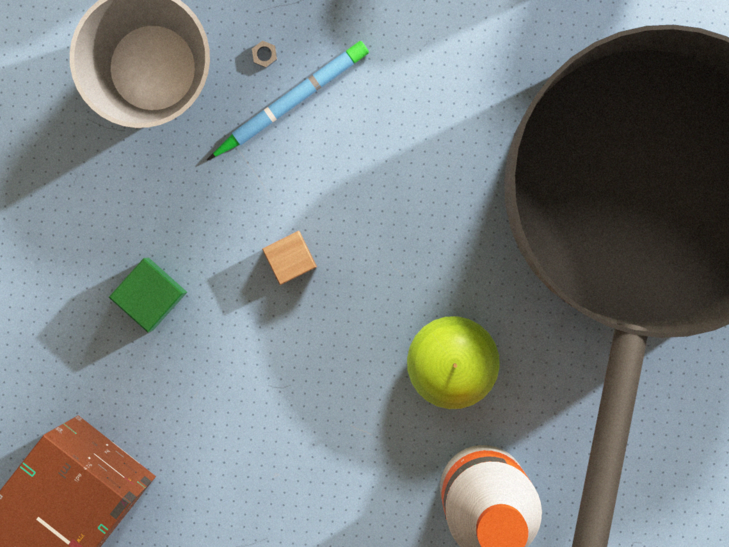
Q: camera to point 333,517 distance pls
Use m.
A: 1.48
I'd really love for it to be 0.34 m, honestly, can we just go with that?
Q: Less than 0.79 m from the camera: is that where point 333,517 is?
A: No
